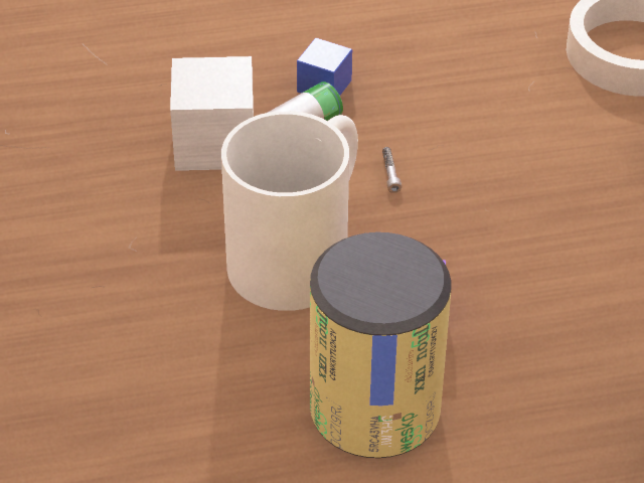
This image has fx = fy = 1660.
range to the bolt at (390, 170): 42.2 inches
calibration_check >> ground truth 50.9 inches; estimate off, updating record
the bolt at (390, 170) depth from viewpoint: 50.9 inches
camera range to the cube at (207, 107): 49.7 inches
